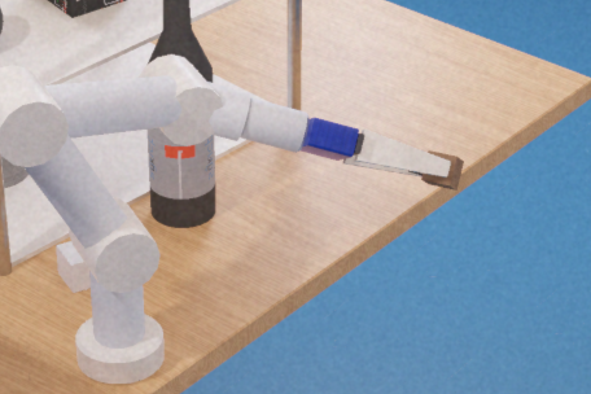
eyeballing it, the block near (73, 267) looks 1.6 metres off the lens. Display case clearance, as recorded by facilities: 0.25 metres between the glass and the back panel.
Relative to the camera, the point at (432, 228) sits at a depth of 3.6 metres.
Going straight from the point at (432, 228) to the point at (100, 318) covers 1.6 metres.
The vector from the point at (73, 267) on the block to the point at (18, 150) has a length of 0.3 metres.
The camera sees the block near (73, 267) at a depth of 2.2 metres.
